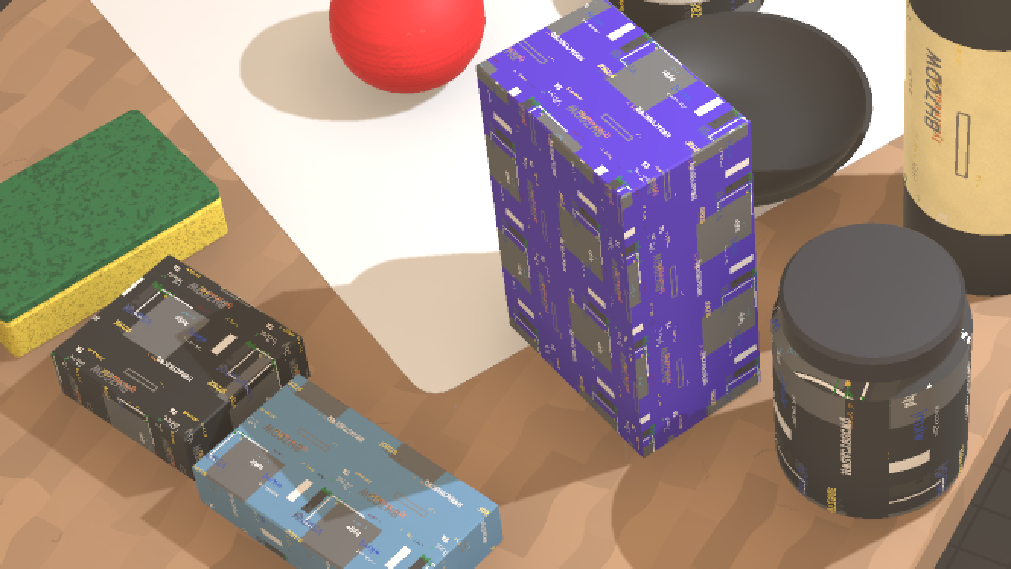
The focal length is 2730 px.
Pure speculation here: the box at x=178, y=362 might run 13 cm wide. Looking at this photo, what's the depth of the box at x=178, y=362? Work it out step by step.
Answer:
Real size ≈ 7.5 cm
Endpoints: (112, 425), (247, 305)
Size in the image = √((247 - 112)² + (425 - 305)²) = 181 px
Distance = focal length × real size / size in the image = 2730 × 7.5 / 181 = 113.1 cm
